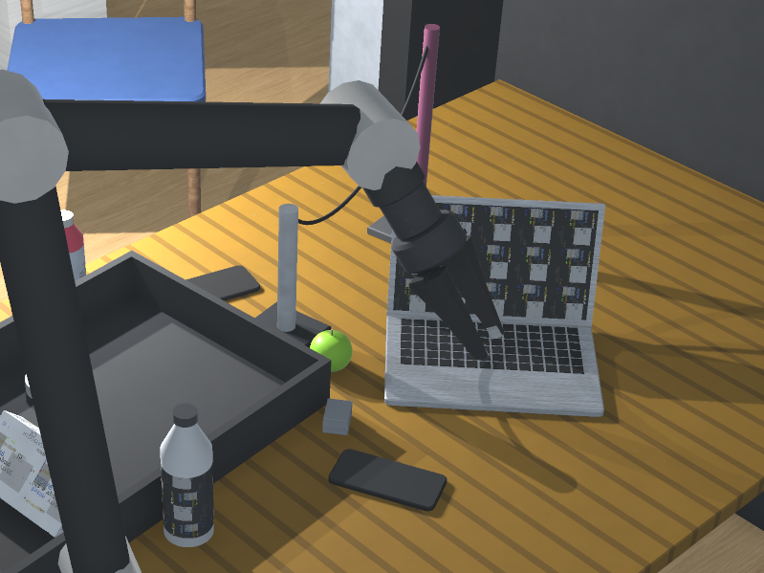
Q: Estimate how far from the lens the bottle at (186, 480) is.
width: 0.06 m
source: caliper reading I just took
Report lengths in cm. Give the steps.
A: Real size = 6.0 cm (as stated)
Opposite edges: (162, 476), (212, 474)
Size in pixels = sqrt((212 - 162)**2 + (476 - 474)**2) = 50 px
Focal length ~ 1510 px
Depth = focal length * real size / size in pixels = 1510 * 6.0 / 50 = 181.2 cm
